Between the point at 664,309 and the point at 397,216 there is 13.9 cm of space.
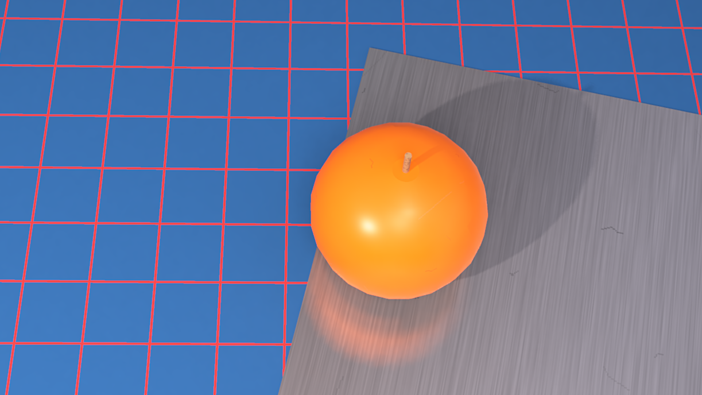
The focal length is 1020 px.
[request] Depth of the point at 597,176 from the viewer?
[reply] 48.1 cm
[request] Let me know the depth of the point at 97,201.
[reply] 46.5 cm
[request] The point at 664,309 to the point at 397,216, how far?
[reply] 13.9 cm
